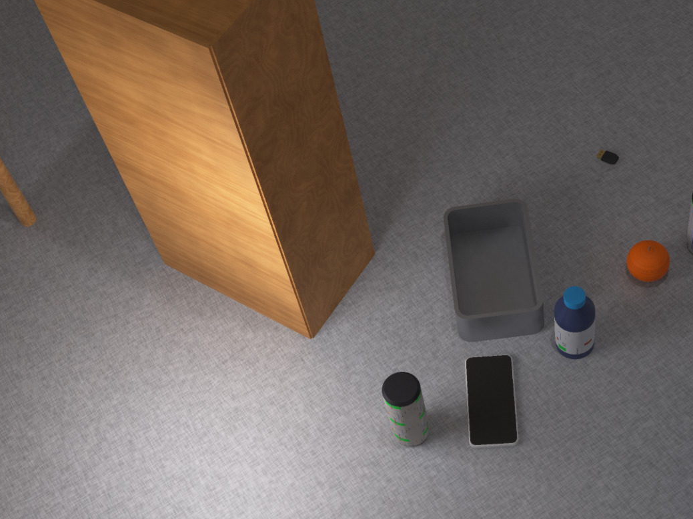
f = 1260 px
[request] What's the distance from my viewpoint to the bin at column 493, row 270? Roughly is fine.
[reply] 194cm
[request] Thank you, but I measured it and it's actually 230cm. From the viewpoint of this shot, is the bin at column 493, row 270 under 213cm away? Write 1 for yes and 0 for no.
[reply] 0
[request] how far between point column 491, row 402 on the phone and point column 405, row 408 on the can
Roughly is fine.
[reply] 20cm
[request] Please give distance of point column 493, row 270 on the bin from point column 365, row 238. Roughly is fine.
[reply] 24cm
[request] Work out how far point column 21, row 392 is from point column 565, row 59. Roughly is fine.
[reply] 125cm
